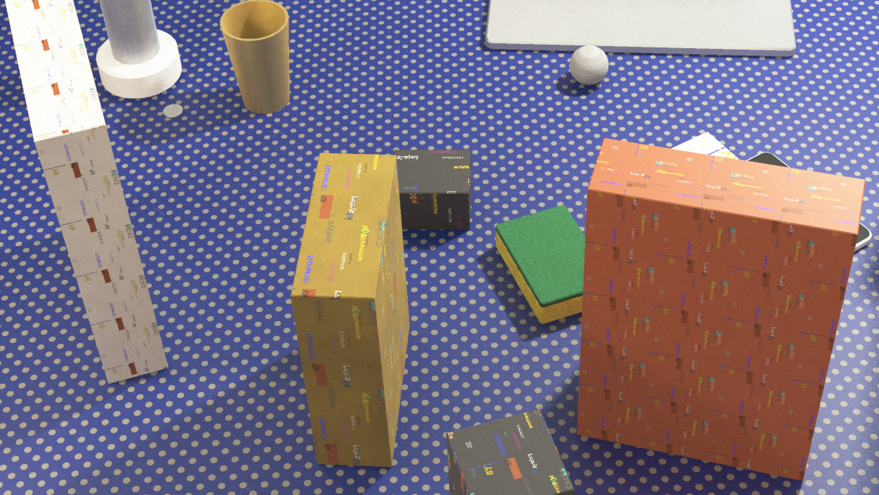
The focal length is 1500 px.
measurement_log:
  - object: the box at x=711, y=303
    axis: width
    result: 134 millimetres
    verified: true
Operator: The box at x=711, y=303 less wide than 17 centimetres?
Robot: Yes
